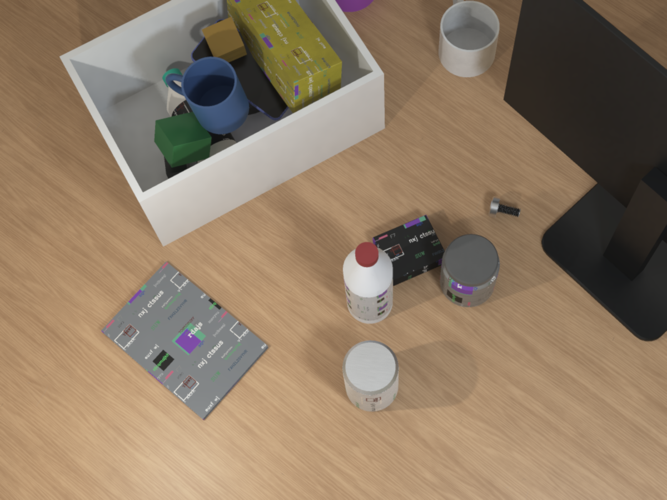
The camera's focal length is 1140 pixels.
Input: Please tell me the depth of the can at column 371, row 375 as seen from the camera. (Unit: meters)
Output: 1.49
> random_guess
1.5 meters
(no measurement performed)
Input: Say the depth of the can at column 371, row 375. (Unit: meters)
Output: 1.49
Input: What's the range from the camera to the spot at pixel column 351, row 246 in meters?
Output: 1.67
